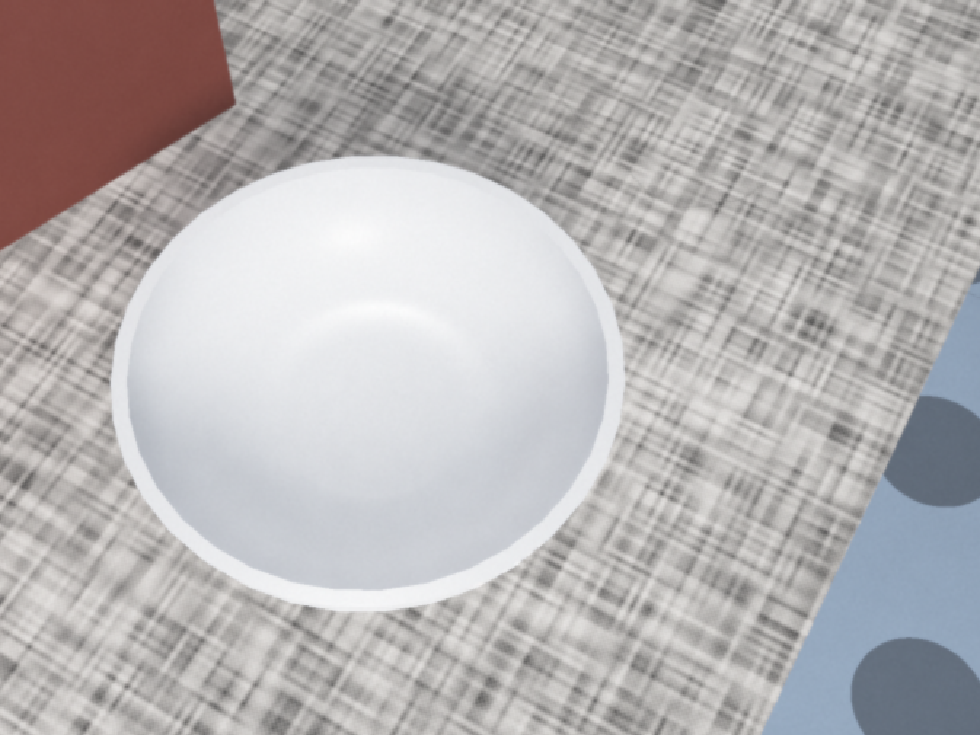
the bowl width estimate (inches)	3.8
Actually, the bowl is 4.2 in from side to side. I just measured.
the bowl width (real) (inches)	4.2
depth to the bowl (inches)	11.5
